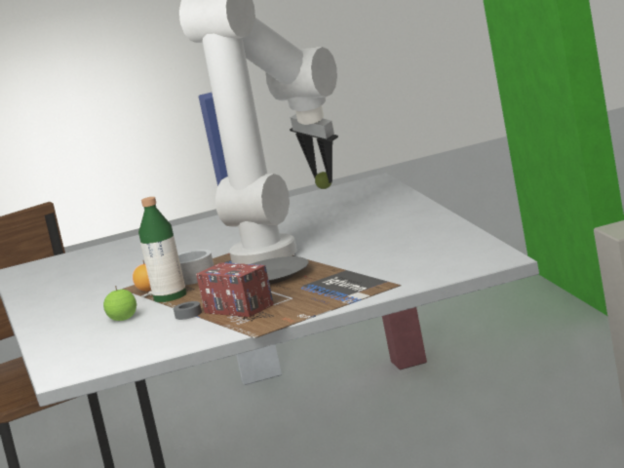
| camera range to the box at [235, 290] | 361 centimetres |
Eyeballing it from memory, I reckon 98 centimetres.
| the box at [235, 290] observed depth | 361 centimetres |
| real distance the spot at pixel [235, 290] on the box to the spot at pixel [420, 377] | 215 centimetres |
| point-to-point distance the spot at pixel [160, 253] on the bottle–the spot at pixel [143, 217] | 8 centimetres |
